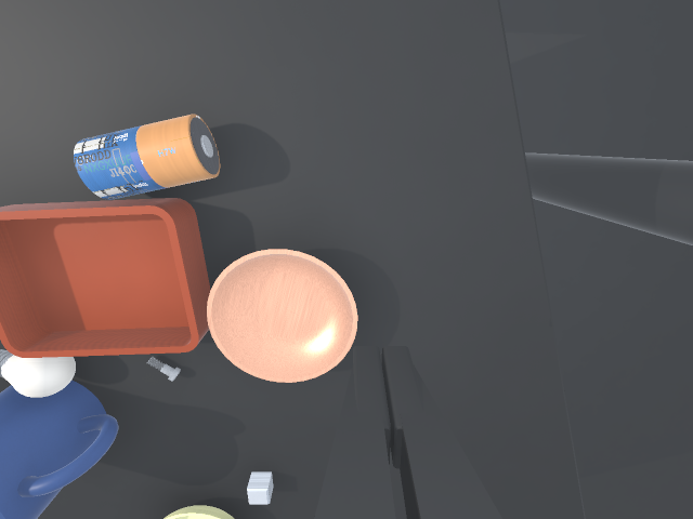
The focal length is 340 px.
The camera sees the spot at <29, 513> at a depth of 19.7 cm.
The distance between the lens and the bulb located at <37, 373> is 21.3 cm.
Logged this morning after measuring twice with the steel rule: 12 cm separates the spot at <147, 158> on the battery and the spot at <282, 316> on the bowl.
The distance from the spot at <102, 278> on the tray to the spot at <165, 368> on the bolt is 7.4 cm.
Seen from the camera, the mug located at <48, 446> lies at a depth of 21.2 cm.
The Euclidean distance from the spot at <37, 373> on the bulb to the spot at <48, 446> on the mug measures 4.6 cm.
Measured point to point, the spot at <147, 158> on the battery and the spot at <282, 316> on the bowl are 12 cm apart.
